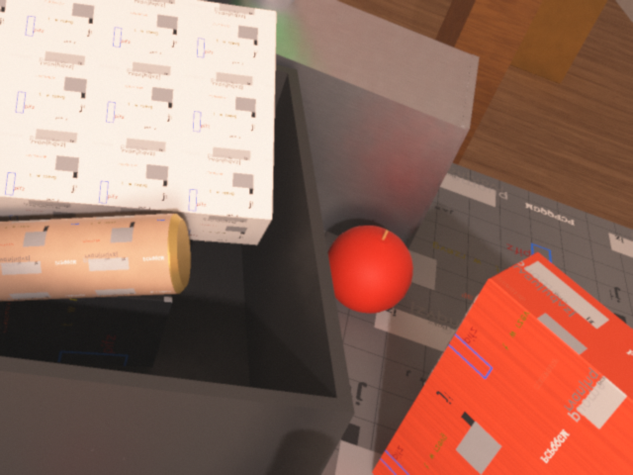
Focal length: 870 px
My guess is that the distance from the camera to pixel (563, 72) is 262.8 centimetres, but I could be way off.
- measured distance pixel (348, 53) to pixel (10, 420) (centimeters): 50.4
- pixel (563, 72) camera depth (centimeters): 356
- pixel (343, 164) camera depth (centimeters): 85
